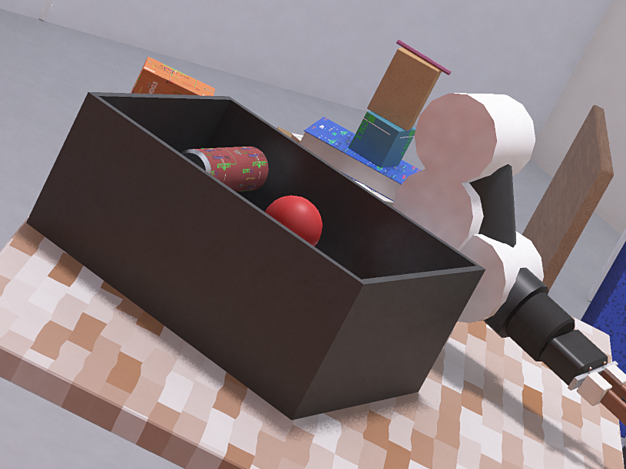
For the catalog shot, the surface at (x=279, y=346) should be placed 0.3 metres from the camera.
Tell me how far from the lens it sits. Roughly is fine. 2.3 metres
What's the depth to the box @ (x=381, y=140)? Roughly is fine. 2.9 metres
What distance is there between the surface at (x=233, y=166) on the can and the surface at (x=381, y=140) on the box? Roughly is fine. 0.4 metres
